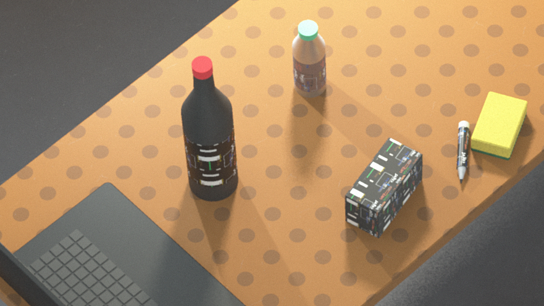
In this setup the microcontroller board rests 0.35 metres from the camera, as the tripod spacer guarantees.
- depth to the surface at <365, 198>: 3.73 metres
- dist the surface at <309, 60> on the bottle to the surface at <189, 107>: 0.27 metres
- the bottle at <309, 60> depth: 3.85 metres
